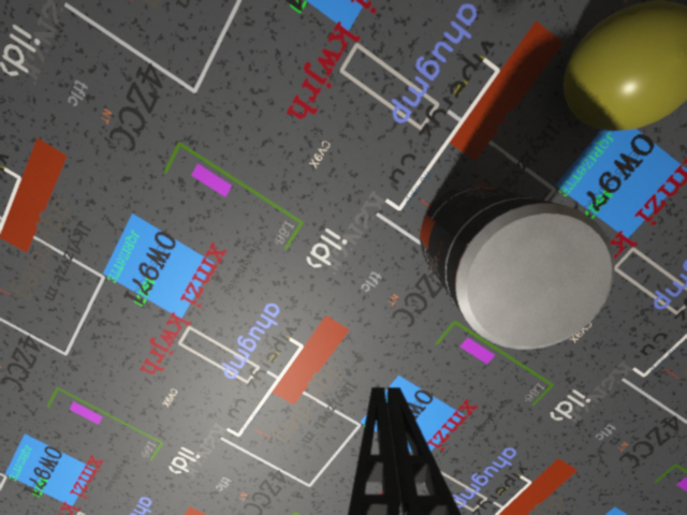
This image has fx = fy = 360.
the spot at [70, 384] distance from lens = 32.2 cm
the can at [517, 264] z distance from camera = 16.4 cm
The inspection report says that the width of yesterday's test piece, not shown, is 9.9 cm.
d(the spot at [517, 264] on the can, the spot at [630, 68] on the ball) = 12.4 cm
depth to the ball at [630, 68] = 18.4 cm
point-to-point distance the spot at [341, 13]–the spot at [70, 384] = 38 cm
